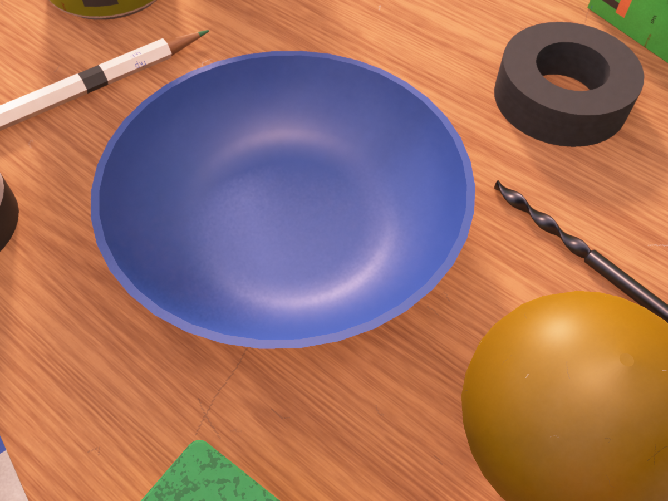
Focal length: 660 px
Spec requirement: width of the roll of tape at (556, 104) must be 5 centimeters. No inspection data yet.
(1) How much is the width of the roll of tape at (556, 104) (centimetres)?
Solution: 6 centimeters
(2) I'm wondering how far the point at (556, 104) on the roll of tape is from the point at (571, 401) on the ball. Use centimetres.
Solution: 16 centimeters
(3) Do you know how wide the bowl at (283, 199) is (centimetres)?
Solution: 14 centimeters
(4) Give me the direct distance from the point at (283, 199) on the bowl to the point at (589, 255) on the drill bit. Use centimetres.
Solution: 12 centimeters
